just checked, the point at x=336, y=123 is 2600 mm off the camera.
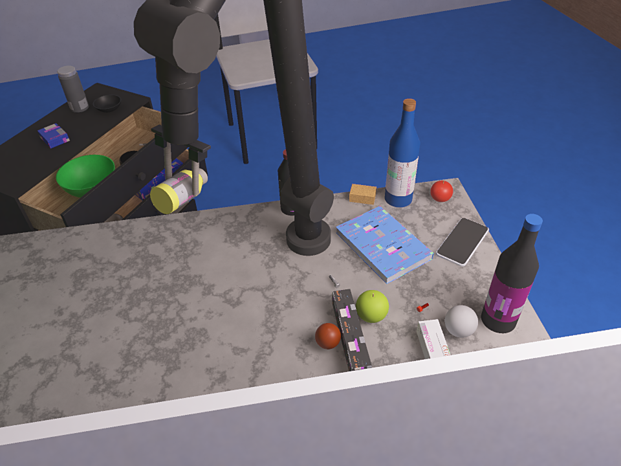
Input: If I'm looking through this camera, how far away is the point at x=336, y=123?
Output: 2600 mm
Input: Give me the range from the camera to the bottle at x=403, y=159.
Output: ~1141 mm
